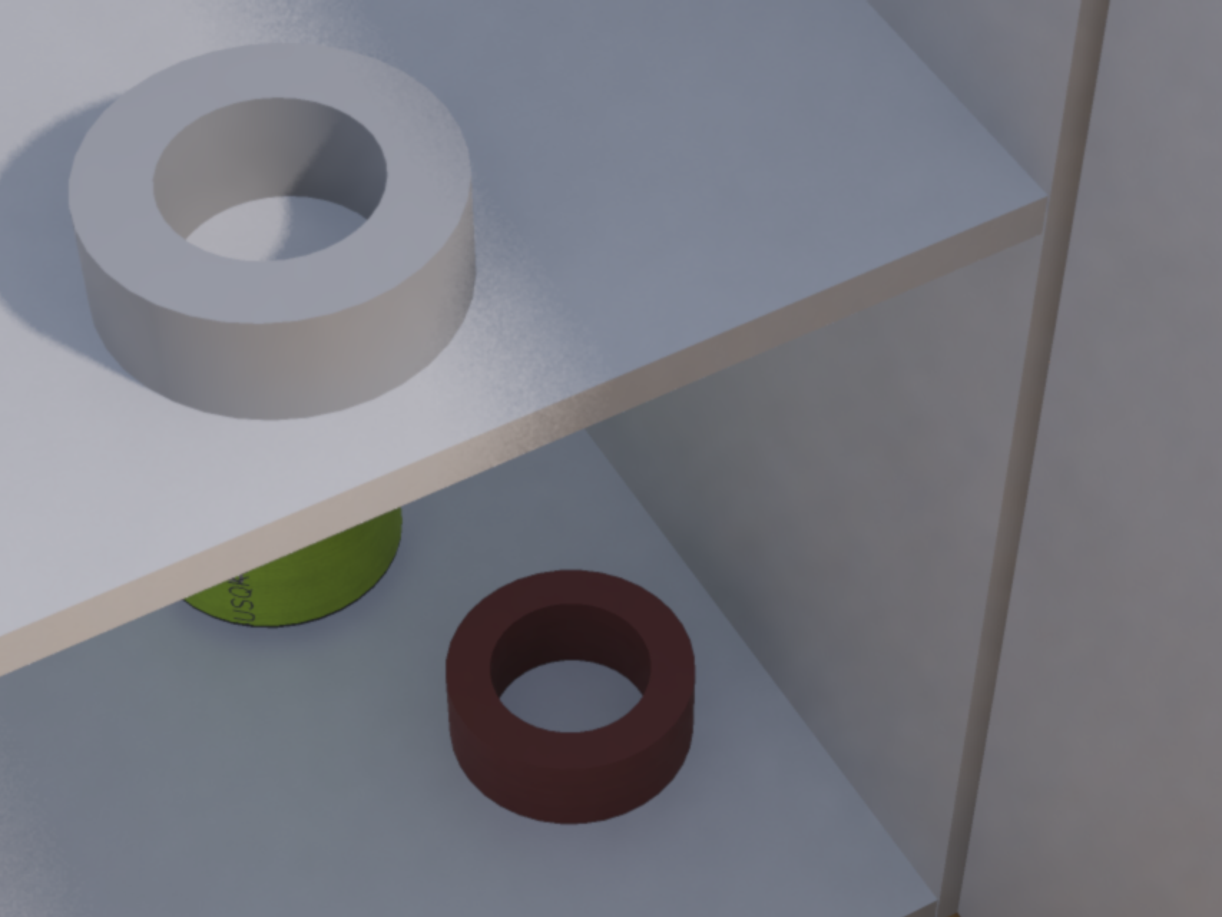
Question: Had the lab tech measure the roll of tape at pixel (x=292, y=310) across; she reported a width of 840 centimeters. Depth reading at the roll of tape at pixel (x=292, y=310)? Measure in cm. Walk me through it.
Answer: 840 centimeters can't be right, so I'll go by the picture.
Real size: about 5.3 cm
Opposite edges: (78, 246), (472, 216)
Size in the image = sqrt((472 - 78)^2 + (246 - 216)^2) = 395 px
Focal length: about 3010 px
Depth = focal length * real size / size in the image = 3010 * 5.3 / 395 = 40.4 cm
